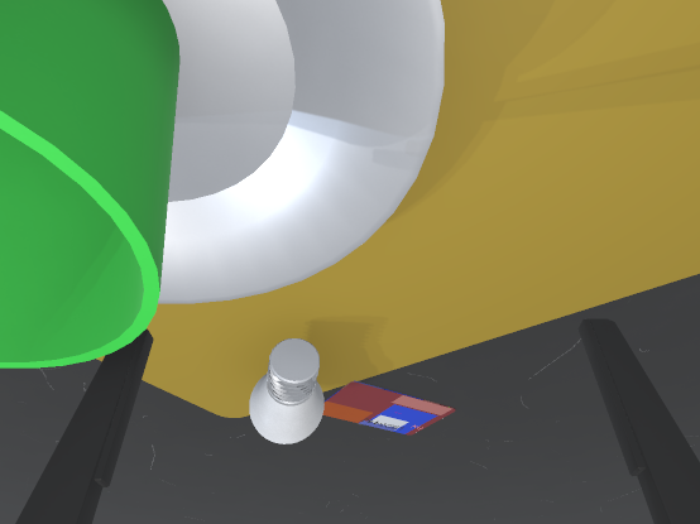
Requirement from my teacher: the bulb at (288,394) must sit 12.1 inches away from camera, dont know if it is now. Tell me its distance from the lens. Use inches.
10.1 inches

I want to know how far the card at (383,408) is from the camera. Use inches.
13.8 inches

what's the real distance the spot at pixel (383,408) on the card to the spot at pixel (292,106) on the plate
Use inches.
9.6 inches

